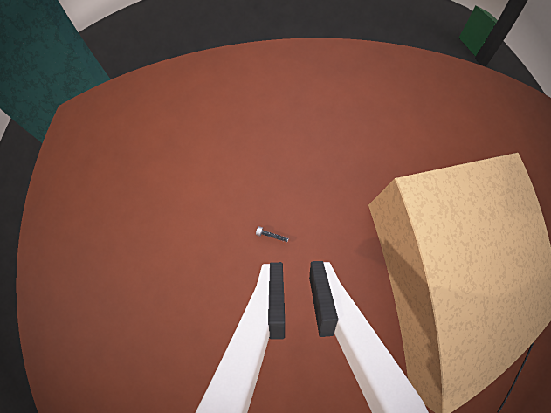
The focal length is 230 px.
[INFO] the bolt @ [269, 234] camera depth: 0.18m
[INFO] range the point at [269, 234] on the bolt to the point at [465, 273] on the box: 0.15m
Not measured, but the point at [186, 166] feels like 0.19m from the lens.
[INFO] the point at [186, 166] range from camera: 0.209m
